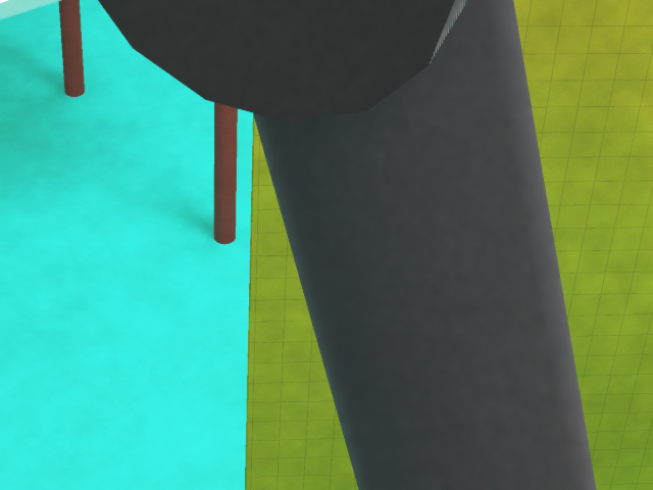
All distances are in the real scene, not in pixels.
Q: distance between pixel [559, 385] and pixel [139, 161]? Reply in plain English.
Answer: I get 67.9 inches.
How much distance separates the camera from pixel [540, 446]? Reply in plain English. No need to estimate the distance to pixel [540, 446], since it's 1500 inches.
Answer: I think there's been a mix-up: it looks like 20.2 inches, not 1500 inches.
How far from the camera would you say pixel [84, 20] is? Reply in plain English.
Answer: It's about 96.5 inches away.
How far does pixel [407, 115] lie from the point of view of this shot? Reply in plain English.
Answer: It's roughly 17.2 inches from the lens.
